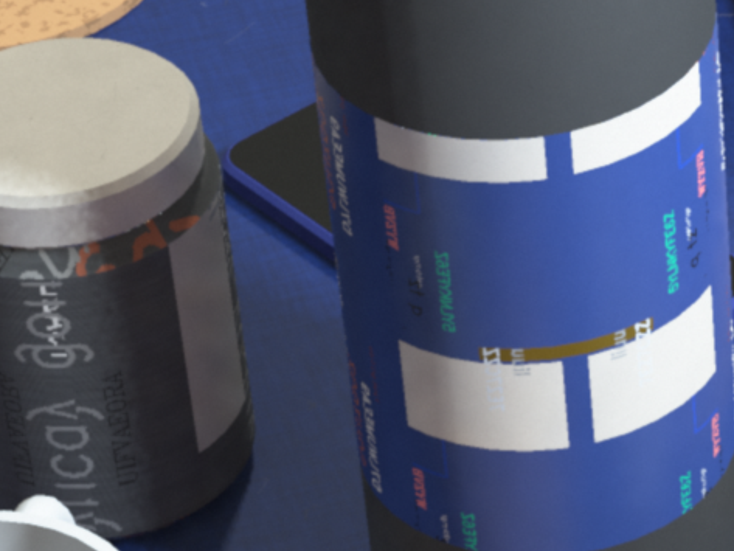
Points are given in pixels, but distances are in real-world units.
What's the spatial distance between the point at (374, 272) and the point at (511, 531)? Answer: 7 centimetres
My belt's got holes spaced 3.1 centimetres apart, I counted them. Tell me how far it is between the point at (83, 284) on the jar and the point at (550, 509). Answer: 12.2 centimetres
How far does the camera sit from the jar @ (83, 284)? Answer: 106.2 centimetres
